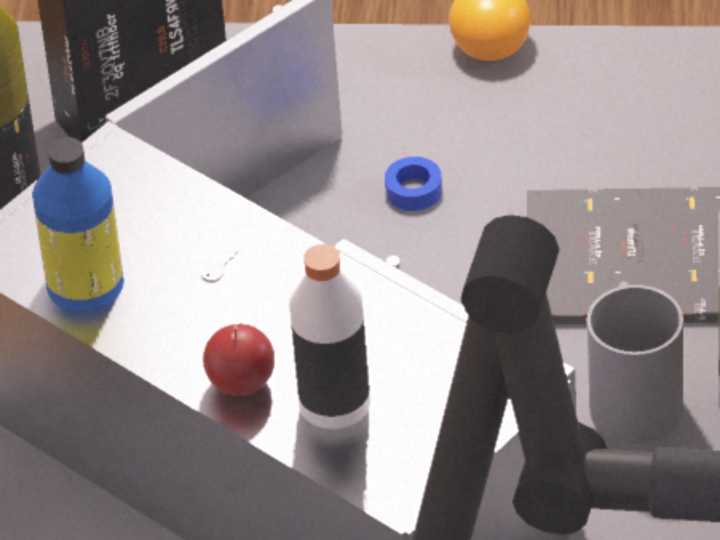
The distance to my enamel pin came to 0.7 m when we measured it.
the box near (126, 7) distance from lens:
4 m
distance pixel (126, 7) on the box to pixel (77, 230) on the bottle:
0.4 m
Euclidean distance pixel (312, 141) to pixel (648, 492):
0.9 m
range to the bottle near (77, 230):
3.6 m
